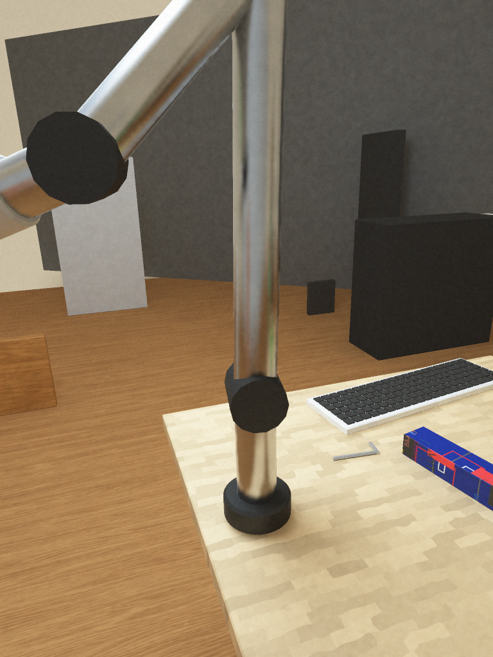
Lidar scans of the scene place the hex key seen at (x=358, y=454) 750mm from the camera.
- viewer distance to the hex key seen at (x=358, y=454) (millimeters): 750
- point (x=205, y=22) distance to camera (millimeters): 397
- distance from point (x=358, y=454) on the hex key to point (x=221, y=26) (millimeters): 618
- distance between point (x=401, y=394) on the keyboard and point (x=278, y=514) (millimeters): 435
